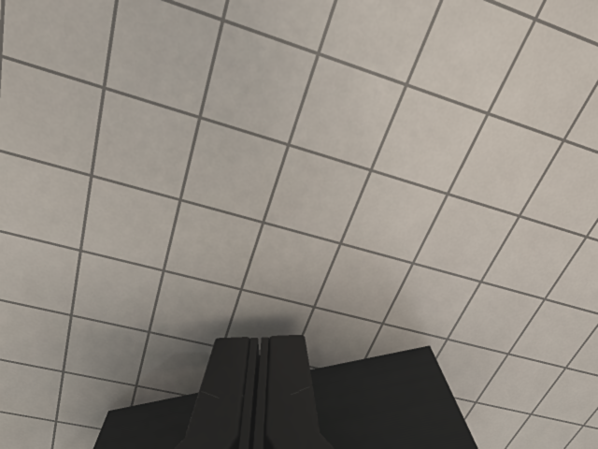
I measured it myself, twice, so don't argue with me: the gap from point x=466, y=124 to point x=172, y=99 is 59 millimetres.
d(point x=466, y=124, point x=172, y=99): 59 millimetres
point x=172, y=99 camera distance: 86 millimetres
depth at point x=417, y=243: 103 millimetres
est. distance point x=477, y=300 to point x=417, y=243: 24 millimetres
